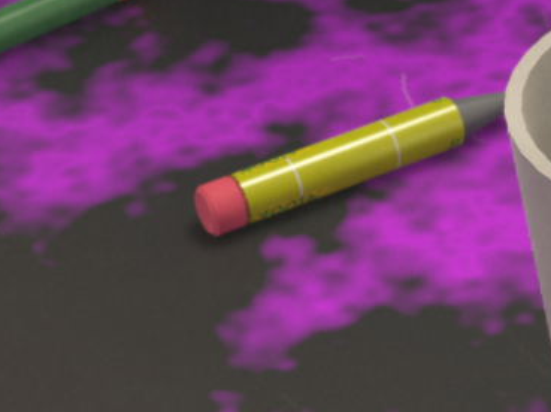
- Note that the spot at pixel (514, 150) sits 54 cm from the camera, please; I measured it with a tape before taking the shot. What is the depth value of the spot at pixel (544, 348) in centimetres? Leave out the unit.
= 65.3
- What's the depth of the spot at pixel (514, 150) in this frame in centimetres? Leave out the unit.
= 54
